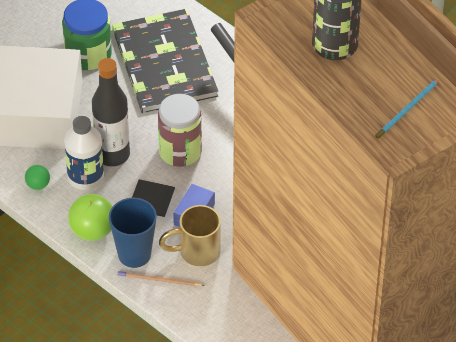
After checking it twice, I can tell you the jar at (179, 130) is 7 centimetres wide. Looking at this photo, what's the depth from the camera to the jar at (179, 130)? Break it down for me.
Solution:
Physical size ≈ 7.0 cm (as stated)
Edges: (158, 129), (201, 129)
Apparent size = 201 − 158 = 43 px
Focal length ≈ 2210 px
Distance from the camera = focal length × physical size / apparent size = 2210 × 7.0 / 43 = 359.8 cm
